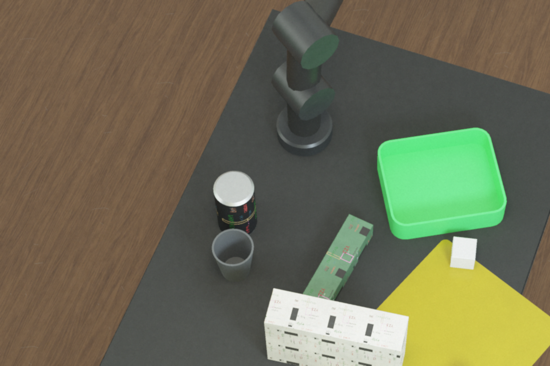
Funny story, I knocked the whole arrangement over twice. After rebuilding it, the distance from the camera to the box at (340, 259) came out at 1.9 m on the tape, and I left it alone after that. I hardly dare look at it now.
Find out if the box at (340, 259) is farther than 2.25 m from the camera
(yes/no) No
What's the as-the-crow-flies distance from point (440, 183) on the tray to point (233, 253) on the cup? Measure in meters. 0.29 m
